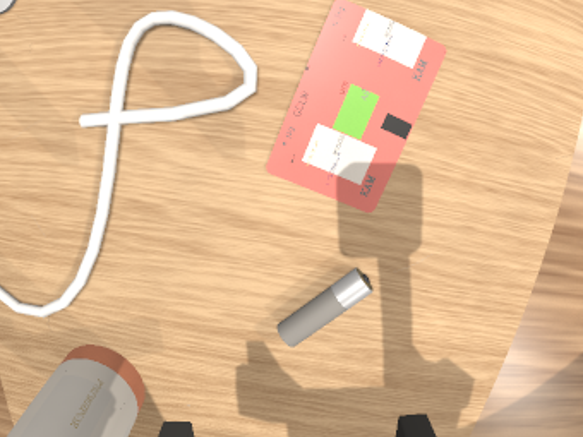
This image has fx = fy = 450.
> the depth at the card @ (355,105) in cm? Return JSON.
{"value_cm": 19.6}
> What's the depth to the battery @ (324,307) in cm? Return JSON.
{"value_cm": 21}
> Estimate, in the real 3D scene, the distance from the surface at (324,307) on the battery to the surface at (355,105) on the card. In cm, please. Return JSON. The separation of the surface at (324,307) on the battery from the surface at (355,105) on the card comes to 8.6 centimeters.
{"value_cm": 8.6}
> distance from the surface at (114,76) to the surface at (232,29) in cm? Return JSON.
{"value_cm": 5.4}
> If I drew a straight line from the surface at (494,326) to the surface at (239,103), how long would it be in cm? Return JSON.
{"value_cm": 16}
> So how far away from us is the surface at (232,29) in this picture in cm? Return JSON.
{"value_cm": 17.1}
